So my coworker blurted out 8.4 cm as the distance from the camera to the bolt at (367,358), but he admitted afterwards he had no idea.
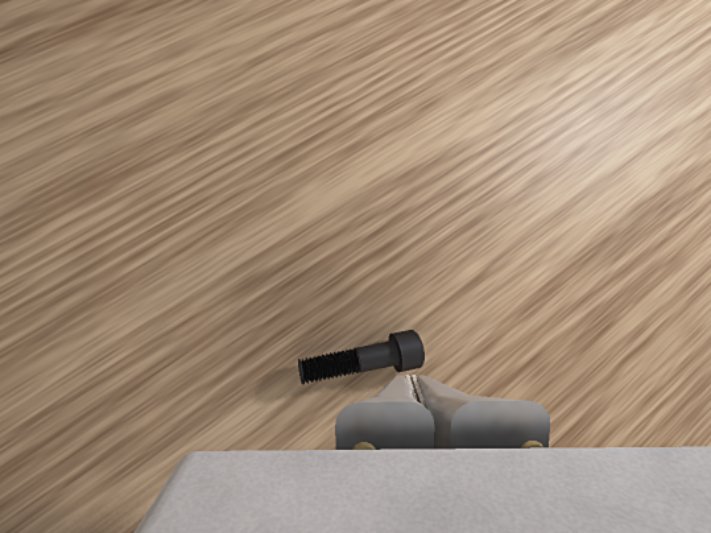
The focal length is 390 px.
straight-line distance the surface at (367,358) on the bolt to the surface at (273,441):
5.8 cm
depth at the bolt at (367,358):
18.1 cm
